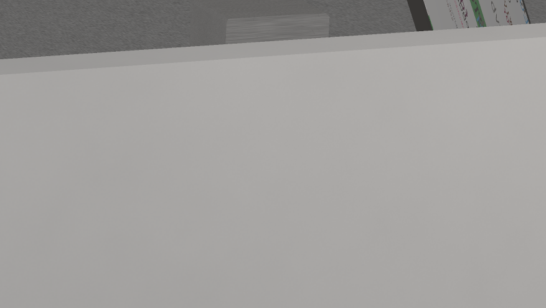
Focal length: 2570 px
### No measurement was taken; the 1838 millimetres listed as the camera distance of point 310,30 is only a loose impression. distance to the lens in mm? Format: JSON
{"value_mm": 3069}

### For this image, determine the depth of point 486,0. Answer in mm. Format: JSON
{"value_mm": 1794}

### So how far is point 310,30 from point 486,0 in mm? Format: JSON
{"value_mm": 1280}

